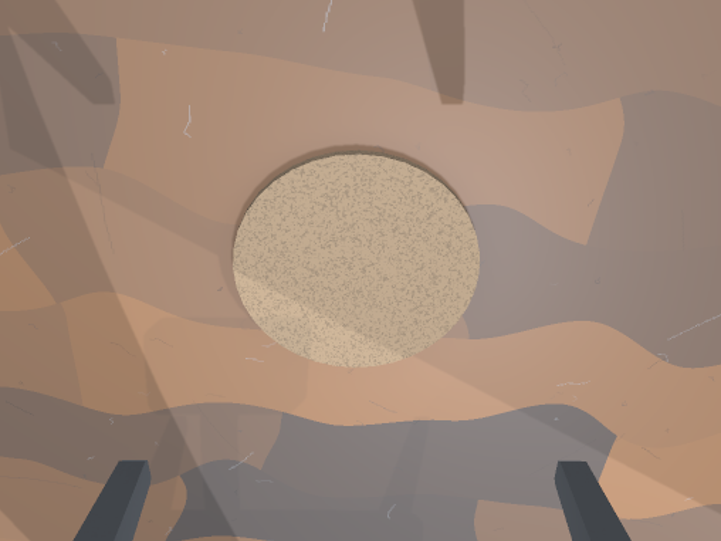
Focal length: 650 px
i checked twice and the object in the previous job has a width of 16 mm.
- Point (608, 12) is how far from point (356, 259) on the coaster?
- Approximately 117 mm.
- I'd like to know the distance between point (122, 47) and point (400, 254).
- Around 118 mm, point to point.
